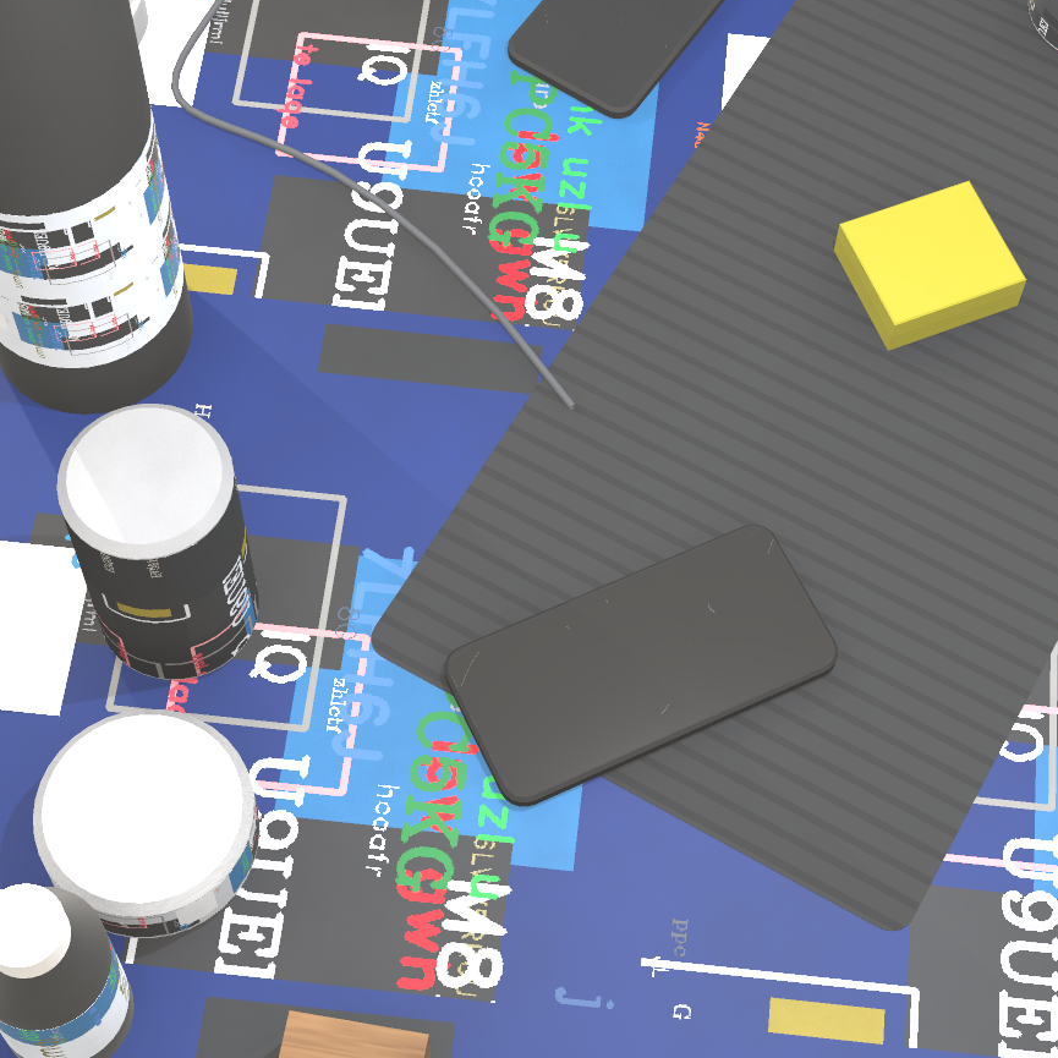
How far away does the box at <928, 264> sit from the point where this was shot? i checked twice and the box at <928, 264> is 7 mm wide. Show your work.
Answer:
7 mm can't be right, so I'll go by the picture.
True span ≈ 7.0 cm
Opposite edges: (855, 290), (1002, 238)
Span in pixels = √((1002 - 855)² + (290 - 238)²) = 156 px
Focal length ≈ 2510 px
Depth = focal length × true span / span in pixels = 2510 × 7.0 / 156 = 112.6 cm
